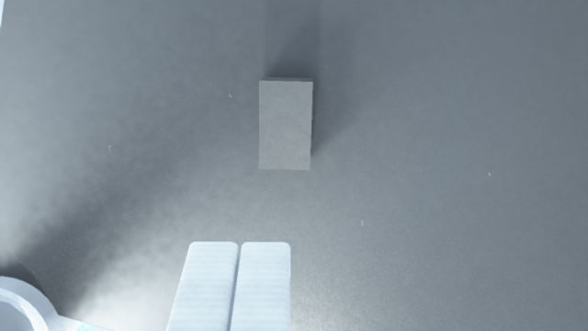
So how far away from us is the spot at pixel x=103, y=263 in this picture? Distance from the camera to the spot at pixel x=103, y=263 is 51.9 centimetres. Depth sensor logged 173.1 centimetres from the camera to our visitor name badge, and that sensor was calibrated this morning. 51.9 centimetres
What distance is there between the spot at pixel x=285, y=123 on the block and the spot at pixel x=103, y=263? about 25.5 centimetres
